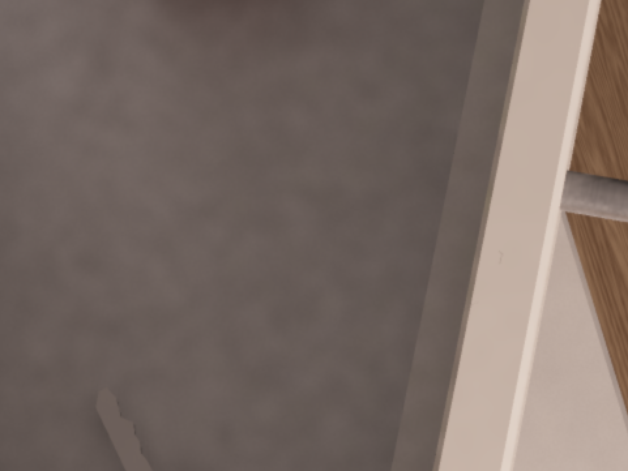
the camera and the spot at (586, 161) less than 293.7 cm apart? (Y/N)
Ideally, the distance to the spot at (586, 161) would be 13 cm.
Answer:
Y
